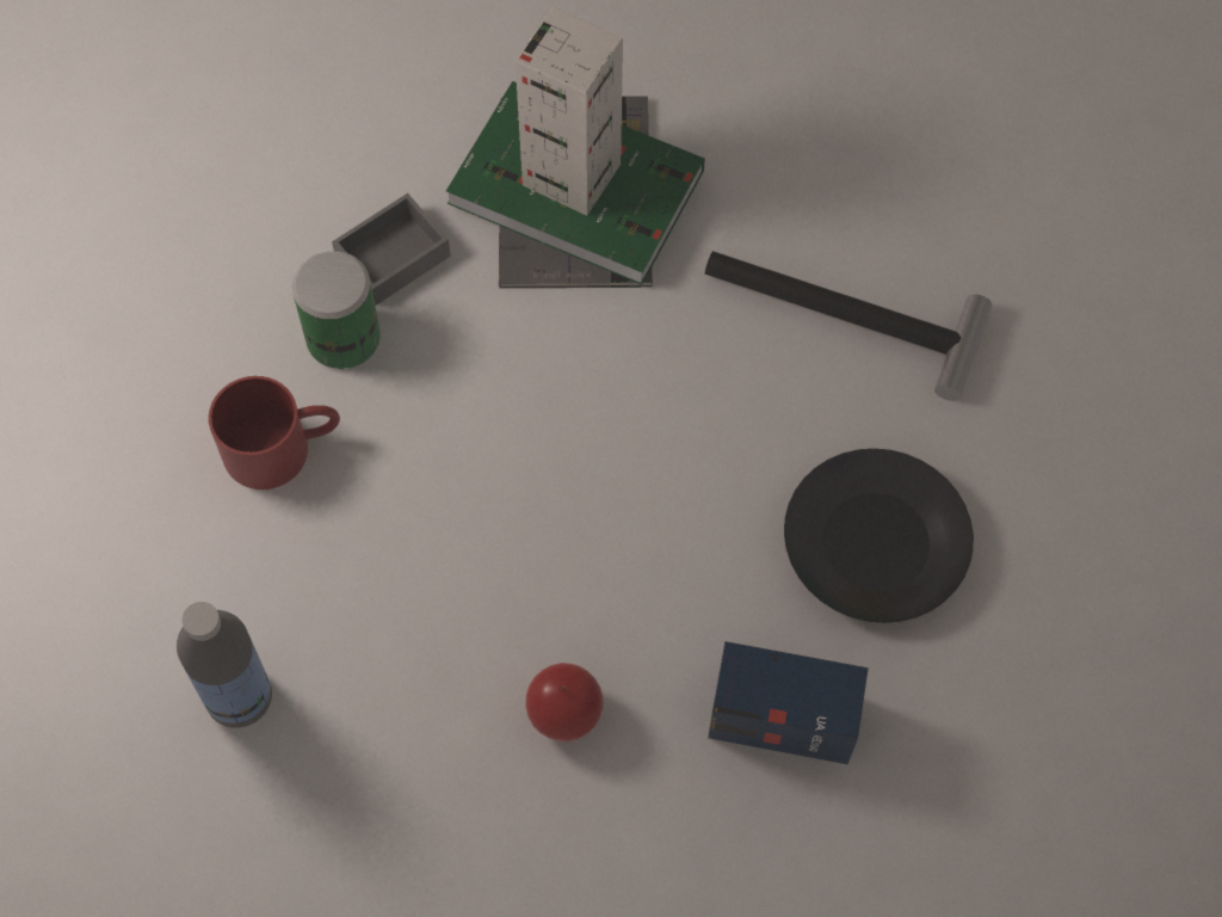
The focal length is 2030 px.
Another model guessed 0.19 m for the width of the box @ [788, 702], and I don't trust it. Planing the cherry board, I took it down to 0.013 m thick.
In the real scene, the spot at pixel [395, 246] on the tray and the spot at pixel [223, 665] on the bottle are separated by 0.53 m, point to point.
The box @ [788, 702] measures 0.13 m across.
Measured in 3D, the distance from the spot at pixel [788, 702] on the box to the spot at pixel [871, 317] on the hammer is 0.44 m.
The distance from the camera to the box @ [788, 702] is 1.78 m.
